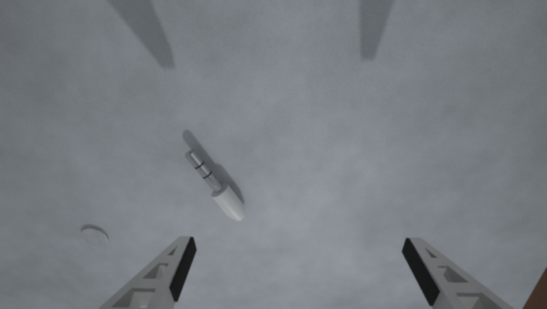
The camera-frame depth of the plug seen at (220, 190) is 0.146 m.
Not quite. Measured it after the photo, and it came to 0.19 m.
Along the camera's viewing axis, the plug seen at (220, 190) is 0.19 m out.
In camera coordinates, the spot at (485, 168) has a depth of 0.189 m.
